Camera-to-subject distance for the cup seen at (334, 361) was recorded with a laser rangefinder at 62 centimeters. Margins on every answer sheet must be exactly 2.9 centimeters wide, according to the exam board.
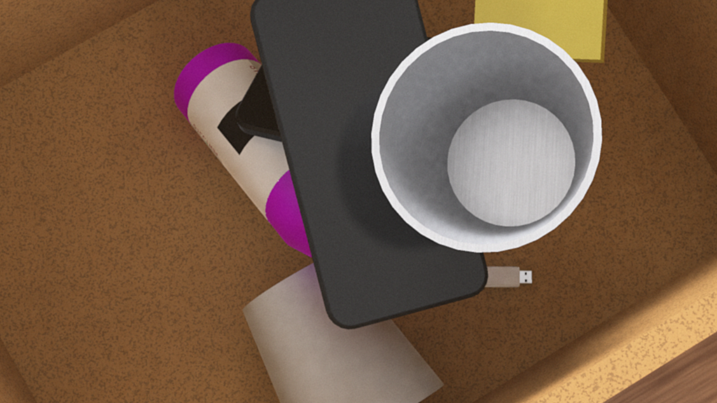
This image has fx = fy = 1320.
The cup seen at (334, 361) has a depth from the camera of 62 centimeters.
